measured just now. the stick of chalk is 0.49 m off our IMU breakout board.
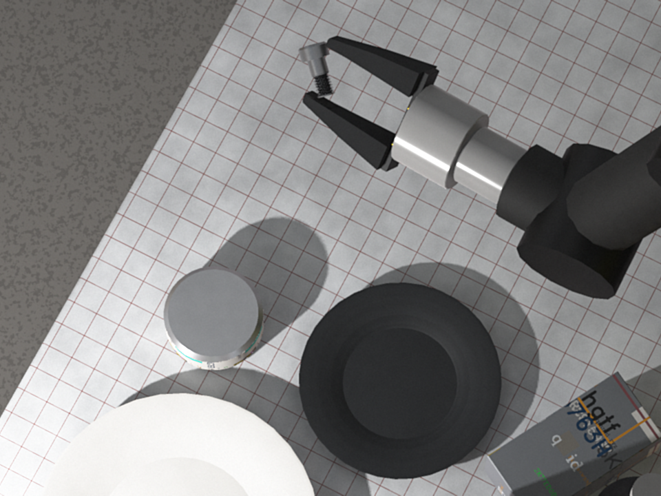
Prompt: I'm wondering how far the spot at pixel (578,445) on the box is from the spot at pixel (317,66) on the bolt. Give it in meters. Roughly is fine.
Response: About 0.4 m.

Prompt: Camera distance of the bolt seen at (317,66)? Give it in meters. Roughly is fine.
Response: The bolt seen at (317,66) sits about 2.4 m away.

